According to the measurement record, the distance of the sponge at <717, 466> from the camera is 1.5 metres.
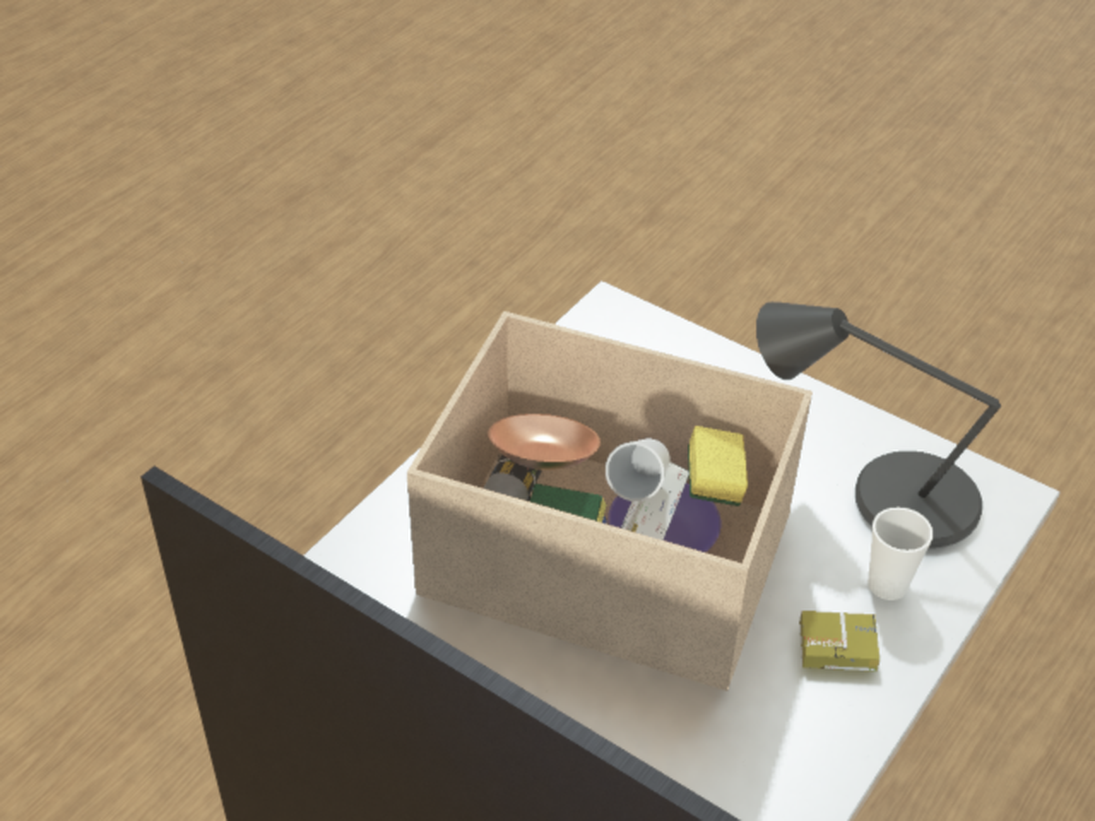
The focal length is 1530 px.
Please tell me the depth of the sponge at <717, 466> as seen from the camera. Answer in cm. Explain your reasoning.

Depth: about 150.0 cm (from the question)
So the depth is 150.0 cm.
